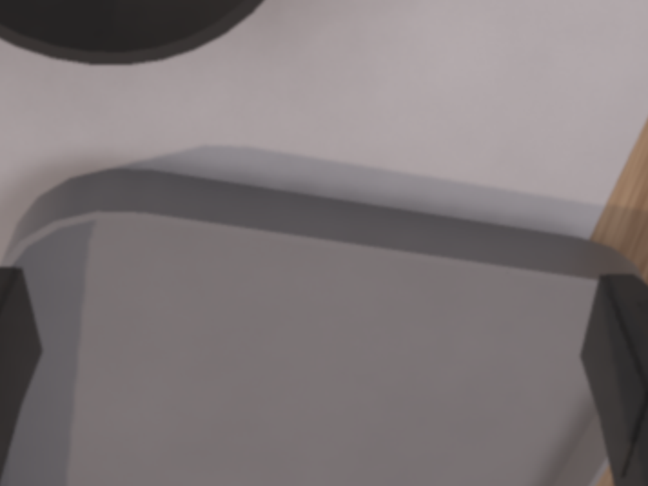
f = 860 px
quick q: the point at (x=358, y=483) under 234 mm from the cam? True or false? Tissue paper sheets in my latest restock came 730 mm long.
false
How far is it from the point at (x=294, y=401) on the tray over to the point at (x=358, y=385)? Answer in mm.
20 mm
